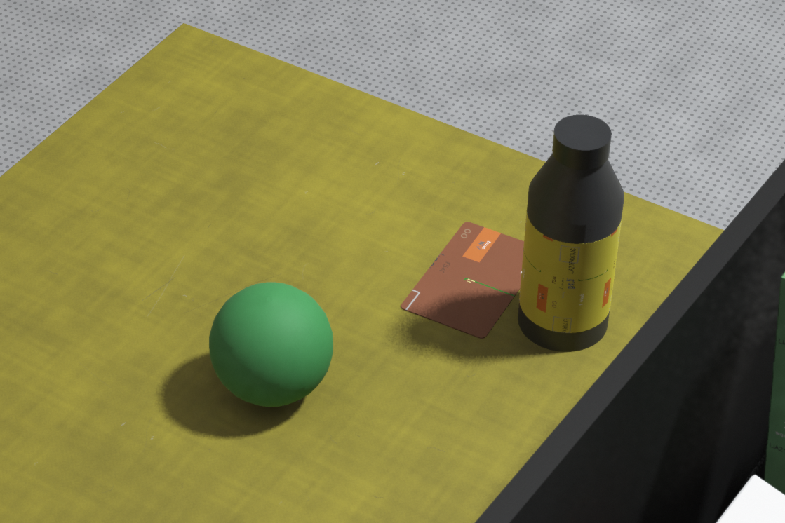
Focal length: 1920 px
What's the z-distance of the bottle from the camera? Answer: about 1.019 metres
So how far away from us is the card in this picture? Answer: about 1.117 metres
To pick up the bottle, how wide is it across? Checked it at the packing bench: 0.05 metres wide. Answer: 0.05 metres
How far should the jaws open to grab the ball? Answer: about 0.065 metres
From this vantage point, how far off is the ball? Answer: about 0.992 metres
